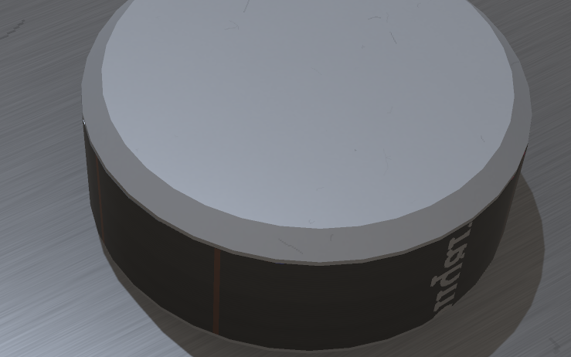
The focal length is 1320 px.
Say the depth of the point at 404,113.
0.241 metres

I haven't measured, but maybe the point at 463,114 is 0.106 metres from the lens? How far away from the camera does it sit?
0.241 metres

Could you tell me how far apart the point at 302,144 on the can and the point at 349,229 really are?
0.02 metres

